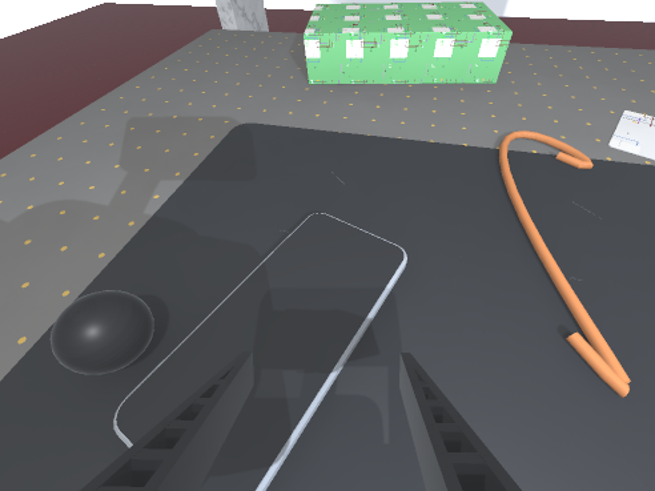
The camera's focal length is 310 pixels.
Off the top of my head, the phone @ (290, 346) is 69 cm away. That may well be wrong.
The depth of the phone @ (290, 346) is 16 cm.
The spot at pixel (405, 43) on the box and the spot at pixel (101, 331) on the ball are 38 cm apart.
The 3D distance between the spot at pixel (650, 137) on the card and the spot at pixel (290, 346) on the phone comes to 38 cm.
